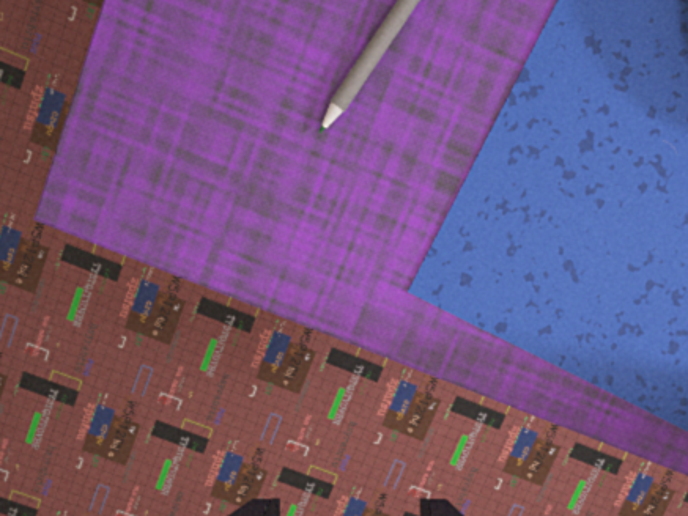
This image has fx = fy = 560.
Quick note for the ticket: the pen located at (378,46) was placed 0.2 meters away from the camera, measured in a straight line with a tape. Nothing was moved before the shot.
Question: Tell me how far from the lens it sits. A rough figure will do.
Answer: 0.2 meters

